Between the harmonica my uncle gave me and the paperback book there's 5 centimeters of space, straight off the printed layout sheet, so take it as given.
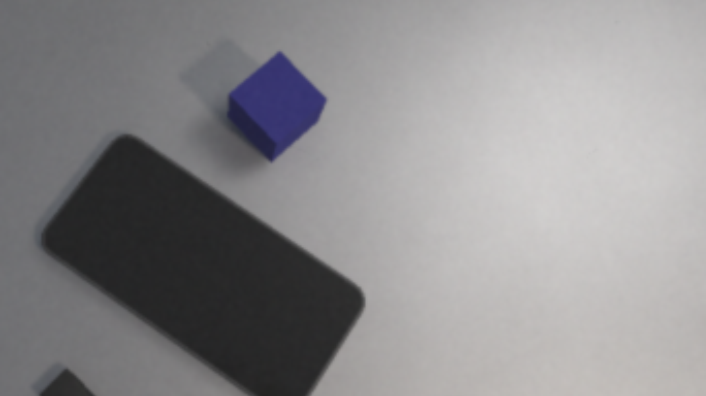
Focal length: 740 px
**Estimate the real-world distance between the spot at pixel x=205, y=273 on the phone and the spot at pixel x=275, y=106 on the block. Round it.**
roughly 9 centimeters

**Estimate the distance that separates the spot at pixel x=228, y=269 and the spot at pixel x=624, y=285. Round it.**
roughly 21 centimeters

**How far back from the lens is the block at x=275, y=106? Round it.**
roughly 37 centimeters

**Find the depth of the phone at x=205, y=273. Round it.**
roughly 37 centimeters

